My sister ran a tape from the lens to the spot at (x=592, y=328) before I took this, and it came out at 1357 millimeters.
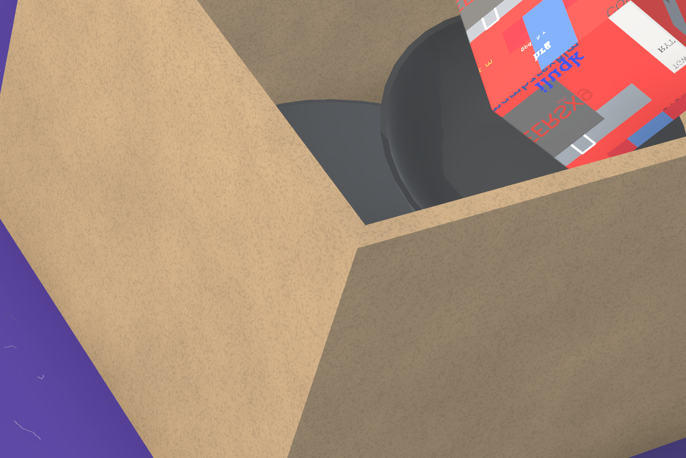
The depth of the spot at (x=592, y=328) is 1357 millimeters.
